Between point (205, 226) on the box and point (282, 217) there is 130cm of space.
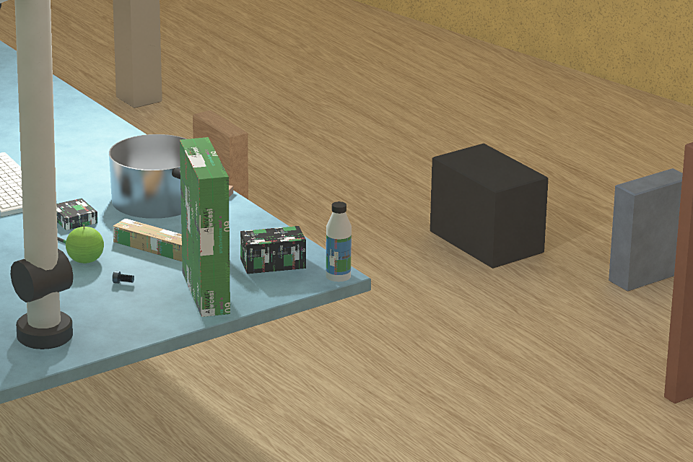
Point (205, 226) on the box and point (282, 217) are 130cm apart.
